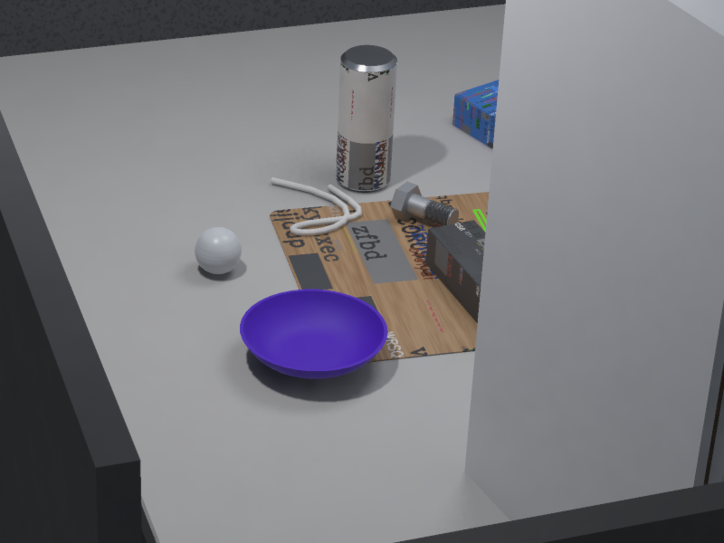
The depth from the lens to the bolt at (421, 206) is 1.89m.
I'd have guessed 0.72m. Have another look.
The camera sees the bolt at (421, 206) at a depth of 1.89m.
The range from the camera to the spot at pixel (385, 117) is 1.91m.
